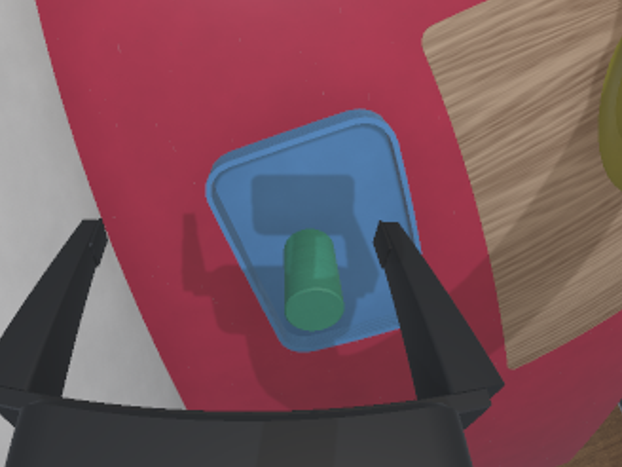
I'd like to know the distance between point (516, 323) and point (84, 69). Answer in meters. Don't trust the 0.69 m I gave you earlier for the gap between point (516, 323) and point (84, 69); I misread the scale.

0.503 m

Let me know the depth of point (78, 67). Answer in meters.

0.246 m

